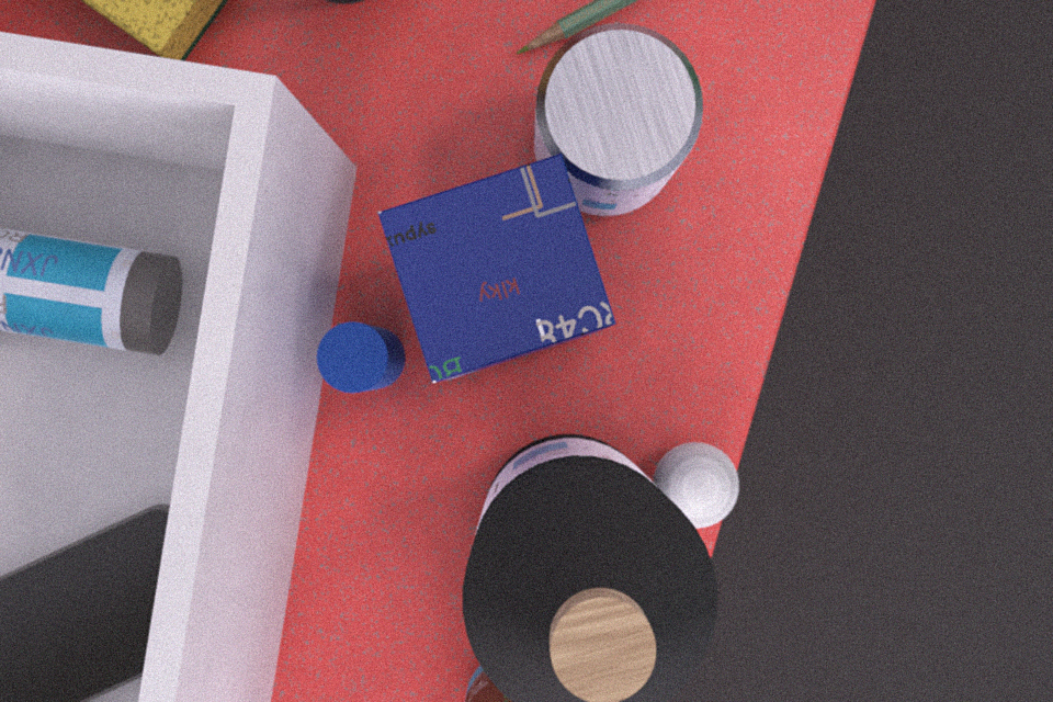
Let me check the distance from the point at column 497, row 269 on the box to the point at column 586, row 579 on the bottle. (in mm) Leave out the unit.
143
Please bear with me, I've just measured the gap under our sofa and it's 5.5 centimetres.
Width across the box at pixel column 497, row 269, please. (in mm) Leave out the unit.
72
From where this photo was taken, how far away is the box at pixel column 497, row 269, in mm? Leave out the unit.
493
